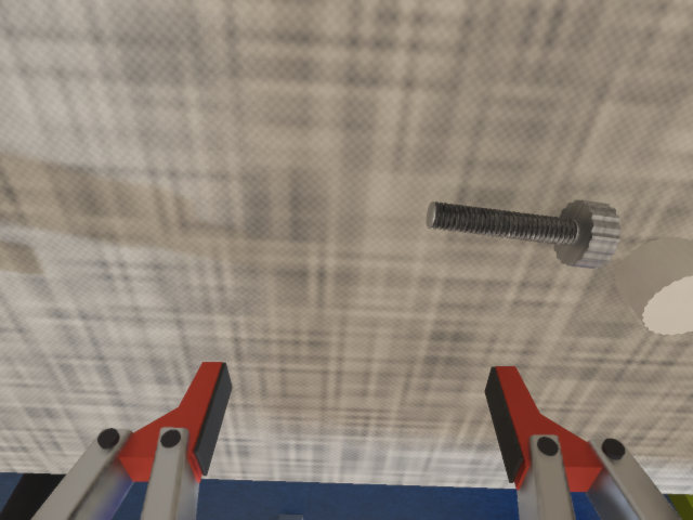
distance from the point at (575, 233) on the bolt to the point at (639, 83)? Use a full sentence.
The segment joining the point at (575, 233) on the bolt and the point at (639, 83) has a length of 4 centimetres.
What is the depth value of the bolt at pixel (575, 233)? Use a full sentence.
Seen from the camera, the bolt at pixel (575, 233) lies at a depth of 12.2 centimetres.
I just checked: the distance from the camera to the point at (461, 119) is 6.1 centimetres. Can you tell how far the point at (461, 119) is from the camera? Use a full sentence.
The range from the camera to the point at (461, 119) is 6.1 centimetres.
